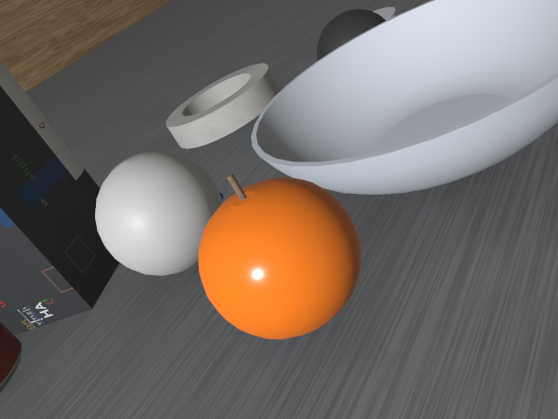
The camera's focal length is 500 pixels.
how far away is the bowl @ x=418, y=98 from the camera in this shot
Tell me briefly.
30.1 centimeters, roughly.
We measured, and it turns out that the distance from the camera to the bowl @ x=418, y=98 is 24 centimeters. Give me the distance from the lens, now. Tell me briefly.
24 centimeters.
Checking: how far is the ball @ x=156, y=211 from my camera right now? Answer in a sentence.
The camera is 18.9 centimeters from the ball @ x=156, y=211.
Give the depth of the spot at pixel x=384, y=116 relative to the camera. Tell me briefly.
24.1 centimeters from the camera.
